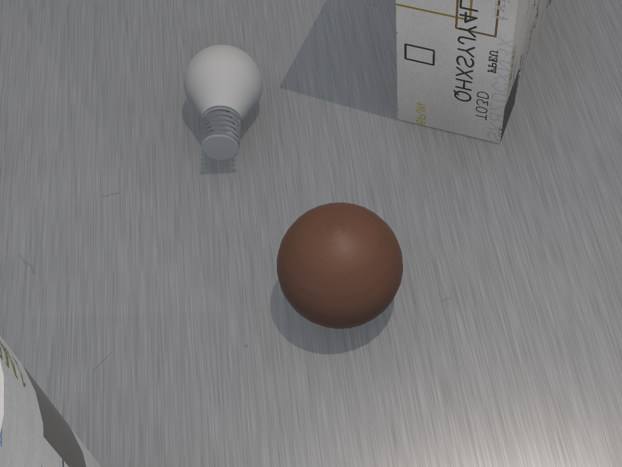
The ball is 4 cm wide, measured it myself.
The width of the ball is 4 cm.
